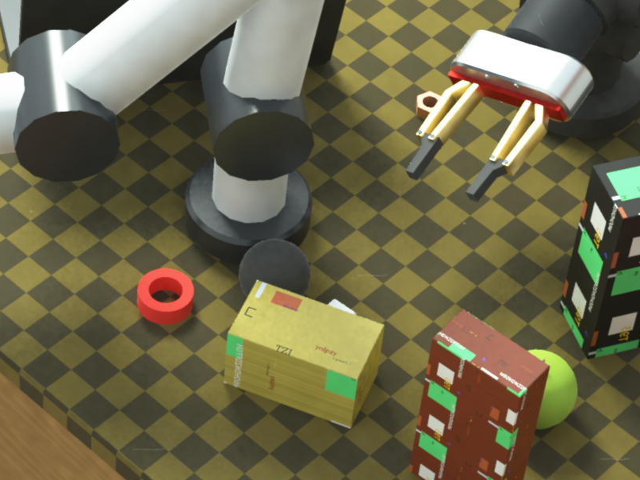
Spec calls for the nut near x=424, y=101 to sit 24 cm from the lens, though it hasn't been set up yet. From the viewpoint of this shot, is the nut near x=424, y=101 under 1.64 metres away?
no
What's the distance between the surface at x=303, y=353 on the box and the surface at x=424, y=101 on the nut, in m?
0.41 metres
